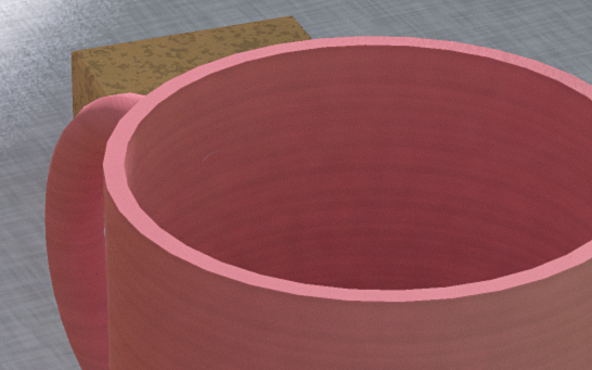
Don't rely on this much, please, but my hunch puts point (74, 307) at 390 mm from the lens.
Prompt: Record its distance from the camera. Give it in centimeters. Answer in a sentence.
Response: The distance from the camera to point (74, 307) is 55.9 cm.

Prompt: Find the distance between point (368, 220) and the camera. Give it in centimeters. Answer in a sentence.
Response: In camera coordinates, point (368, 220) has a depth of 54 cm.

